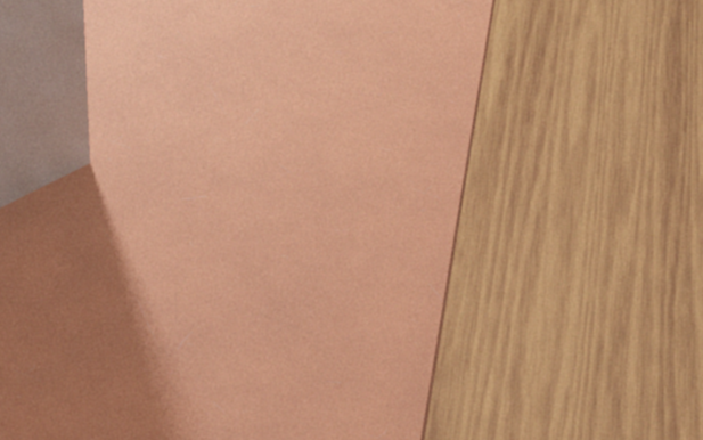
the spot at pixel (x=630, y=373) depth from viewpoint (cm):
182.5
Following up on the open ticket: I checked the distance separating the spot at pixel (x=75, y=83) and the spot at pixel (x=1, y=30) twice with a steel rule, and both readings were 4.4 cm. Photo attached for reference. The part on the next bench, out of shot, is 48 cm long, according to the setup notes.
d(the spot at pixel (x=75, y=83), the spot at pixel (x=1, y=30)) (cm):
4.4
